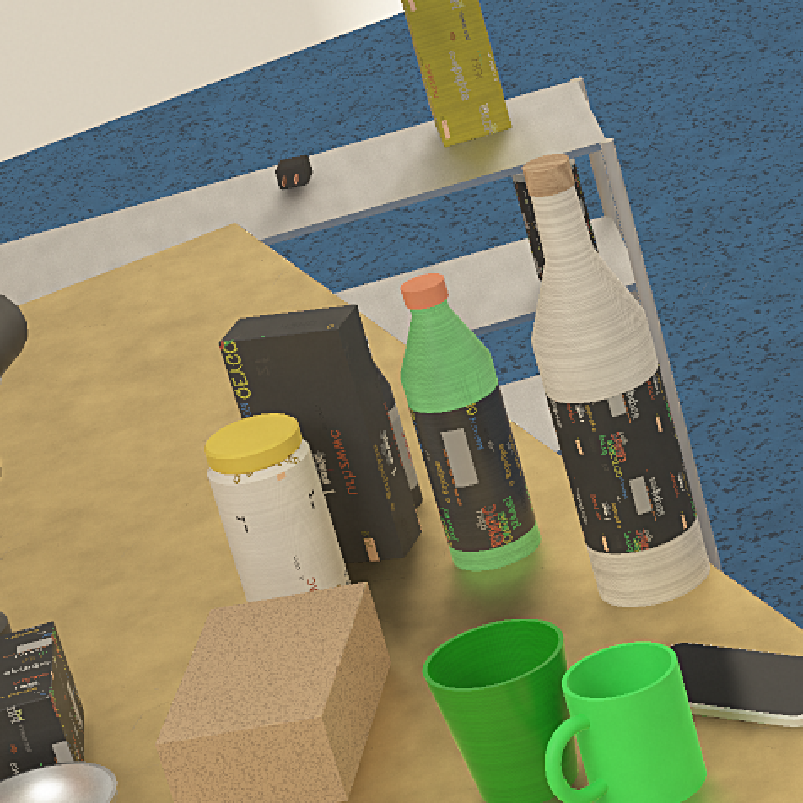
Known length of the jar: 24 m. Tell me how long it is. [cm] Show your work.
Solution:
24 m can't be right, so I'll go by the picture.
Depth ≈ 263.3 cm
Opposite edges: (245, 418), (298, 592)
Size in the image = √((298 - 245)² + (592 - 418)²) = 182 px
Focal length ≈ 3880 px
True size = depth × size in the image / focal length = 263.3 × 182 / 3880 = 12.4 cm
